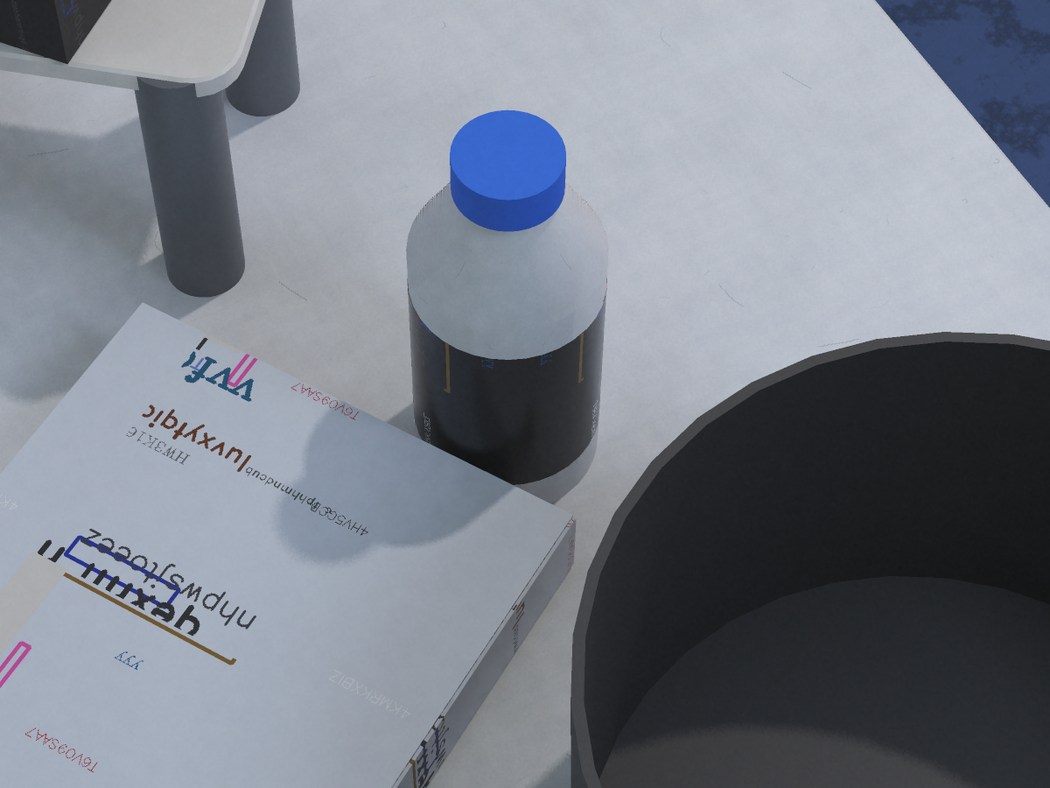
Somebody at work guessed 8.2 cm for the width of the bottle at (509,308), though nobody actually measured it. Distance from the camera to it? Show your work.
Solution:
Physical span ≈ 5.3 cm
Edges: (409, 300), (604, 310)
Apparent span = √((604 - 409)² + (310 - 300)²) = 195 px
Focal length ≈ 2530 px
Distance from the camera = focal length · physical span / apparent span = 2530 · 5.3 / 195 = 68.8 cm
